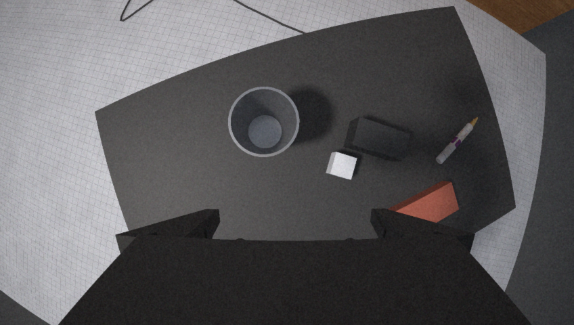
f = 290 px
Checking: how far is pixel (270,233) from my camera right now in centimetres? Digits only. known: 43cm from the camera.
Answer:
43
